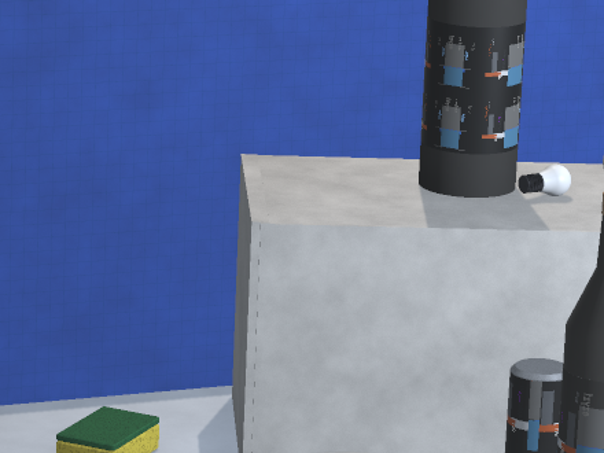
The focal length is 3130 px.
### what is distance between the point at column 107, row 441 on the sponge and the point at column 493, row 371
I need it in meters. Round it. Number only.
0.3

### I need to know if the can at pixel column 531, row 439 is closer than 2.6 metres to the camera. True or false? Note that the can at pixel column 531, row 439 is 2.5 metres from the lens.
True.

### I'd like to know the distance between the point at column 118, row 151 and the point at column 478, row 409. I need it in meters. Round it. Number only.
0.5

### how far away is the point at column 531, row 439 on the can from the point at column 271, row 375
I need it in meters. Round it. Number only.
0.2

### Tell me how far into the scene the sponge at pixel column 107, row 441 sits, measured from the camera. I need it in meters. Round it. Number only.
2.6

